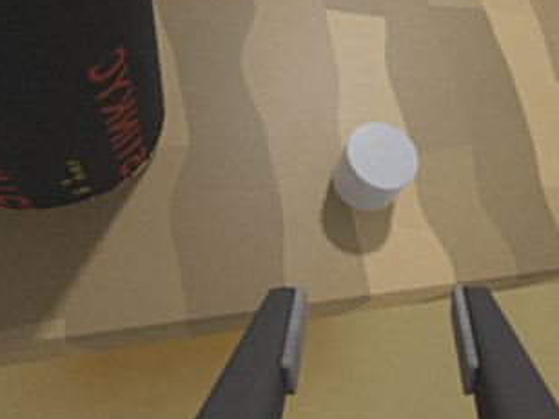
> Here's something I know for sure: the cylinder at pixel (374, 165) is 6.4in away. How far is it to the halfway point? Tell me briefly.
It works out to 3.2in.
